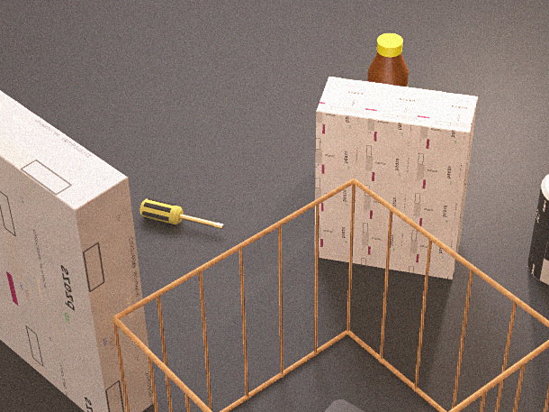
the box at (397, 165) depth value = 1317 mm.
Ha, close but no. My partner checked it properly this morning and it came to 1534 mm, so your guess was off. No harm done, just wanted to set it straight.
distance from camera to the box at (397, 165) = 1534 mm.
